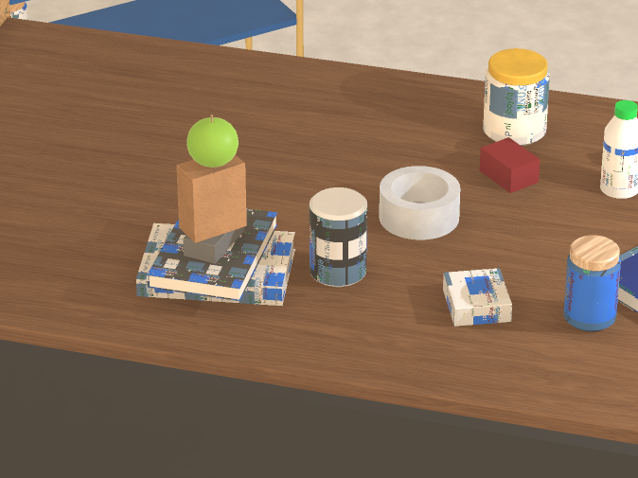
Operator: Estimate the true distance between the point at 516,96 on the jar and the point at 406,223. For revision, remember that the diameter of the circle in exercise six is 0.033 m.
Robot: approx 0.3 m
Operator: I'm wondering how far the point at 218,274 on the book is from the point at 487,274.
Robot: It's about 0.3 m.
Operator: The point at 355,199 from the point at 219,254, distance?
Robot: They're about 0.2 m apart.
